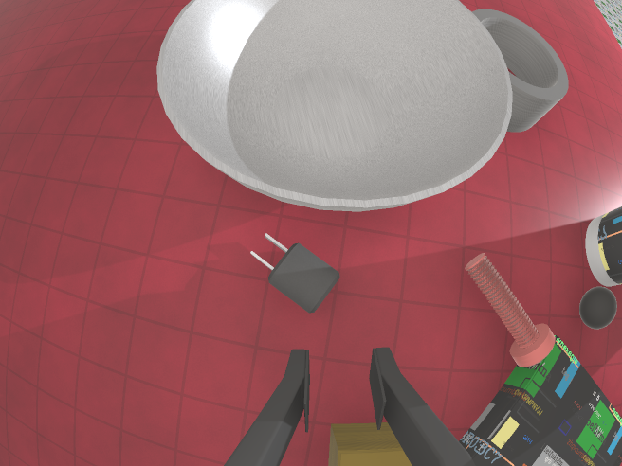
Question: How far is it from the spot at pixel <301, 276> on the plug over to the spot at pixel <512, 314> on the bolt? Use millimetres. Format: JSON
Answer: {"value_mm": 127}

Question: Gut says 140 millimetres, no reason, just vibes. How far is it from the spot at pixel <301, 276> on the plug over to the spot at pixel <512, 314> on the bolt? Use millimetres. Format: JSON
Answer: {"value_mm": 127}

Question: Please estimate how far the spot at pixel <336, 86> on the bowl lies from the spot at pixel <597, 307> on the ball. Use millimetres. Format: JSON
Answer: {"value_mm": 248}

